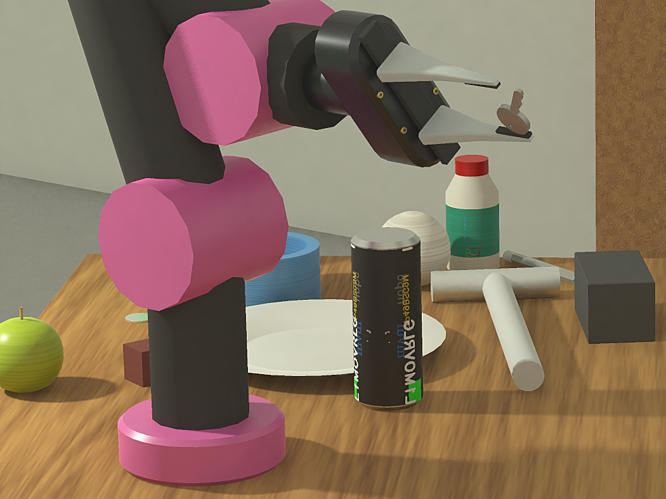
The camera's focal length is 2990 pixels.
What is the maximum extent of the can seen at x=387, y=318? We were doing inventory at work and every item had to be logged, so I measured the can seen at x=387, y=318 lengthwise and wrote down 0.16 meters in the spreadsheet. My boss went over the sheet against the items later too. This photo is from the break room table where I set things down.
0.16 meters
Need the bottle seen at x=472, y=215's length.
0.12 meters
